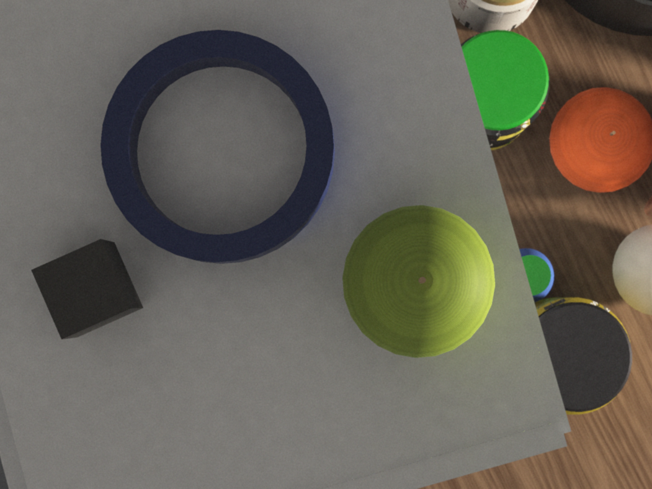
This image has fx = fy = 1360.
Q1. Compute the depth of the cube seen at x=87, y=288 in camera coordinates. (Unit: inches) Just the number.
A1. 22.5

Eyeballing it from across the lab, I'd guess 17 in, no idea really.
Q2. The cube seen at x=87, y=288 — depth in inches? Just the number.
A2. 22.5

